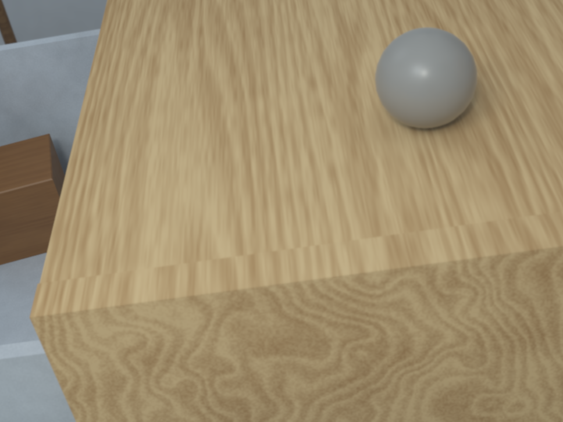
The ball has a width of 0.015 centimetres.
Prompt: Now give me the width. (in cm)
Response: That 0.015 centimetres doesn't fit this picture. I'd estimate 3.9 centimetres.

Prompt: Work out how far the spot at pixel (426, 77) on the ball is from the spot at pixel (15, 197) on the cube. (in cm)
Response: 32.4 centimetres

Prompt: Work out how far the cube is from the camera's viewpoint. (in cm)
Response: 57.3 centimetres

